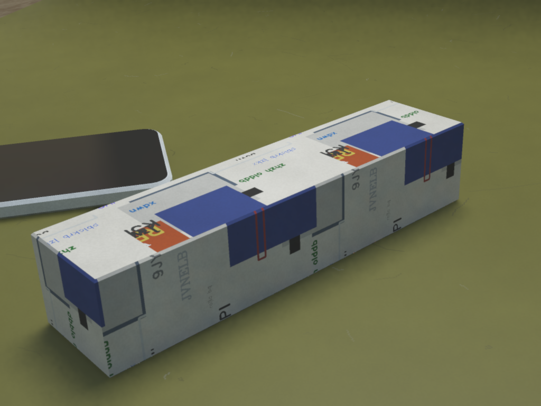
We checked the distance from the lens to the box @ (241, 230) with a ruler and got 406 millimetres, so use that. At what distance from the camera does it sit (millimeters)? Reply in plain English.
The camera is 406 millimetres from the box @ (241, 230).
